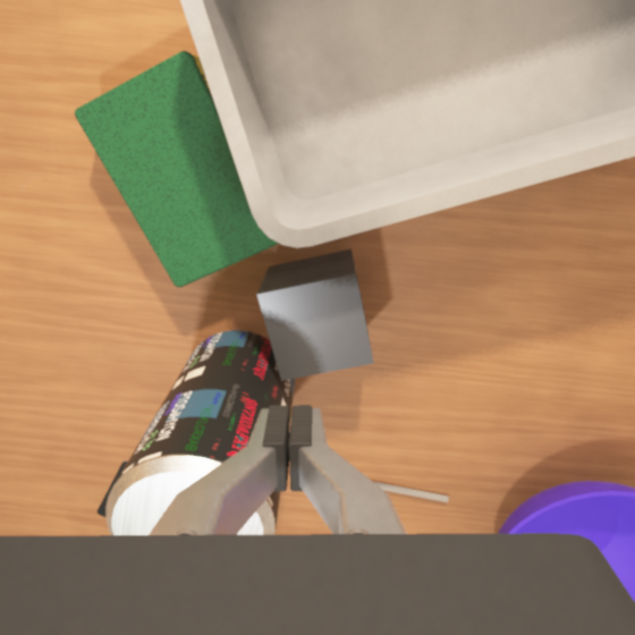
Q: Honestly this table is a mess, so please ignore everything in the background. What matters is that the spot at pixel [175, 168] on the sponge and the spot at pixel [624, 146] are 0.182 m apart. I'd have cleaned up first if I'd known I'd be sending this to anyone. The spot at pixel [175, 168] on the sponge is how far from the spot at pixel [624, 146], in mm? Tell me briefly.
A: From what you told me, 182 millimetres.
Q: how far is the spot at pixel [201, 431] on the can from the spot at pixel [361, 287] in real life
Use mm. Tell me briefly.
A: 126 millimetres
